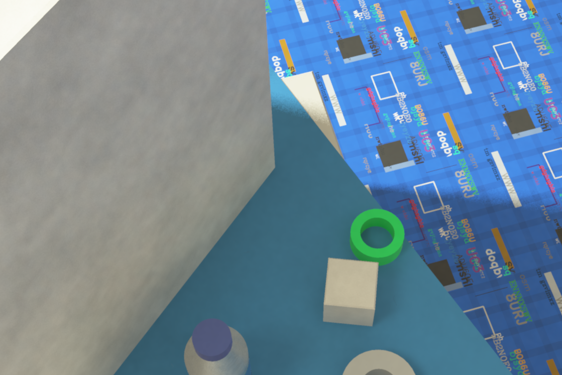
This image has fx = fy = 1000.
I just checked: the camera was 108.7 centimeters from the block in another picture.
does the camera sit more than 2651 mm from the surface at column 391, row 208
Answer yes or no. No
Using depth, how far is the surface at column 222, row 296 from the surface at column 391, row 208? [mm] About 948 mm, straight-line.
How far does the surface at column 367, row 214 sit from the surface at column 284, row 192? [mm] Roughly 87 mm in a straight line.
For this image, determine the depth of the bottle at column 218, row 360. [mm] About 764 mm.
